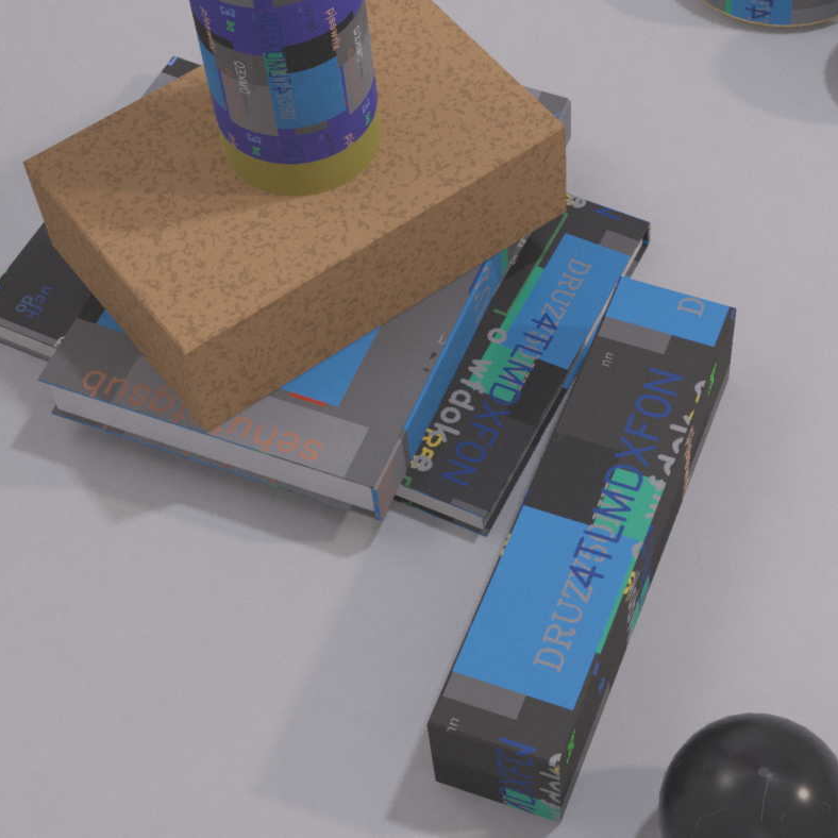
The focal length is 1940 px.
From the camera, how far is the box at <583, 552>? It's about 22.5 in away.
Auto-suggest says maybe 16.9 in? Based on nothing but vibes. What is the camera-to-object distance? Somewhere near 22.5 in.
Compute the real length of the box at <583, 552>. Probably 6.7 in.
